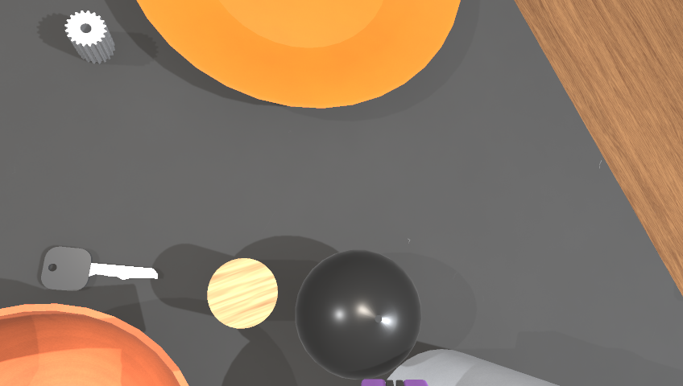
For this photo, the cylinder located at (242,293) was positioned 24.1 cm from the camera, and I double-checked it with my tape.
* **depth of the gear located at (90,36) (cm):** 25.4
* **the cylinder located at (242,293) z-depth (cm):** 24.1
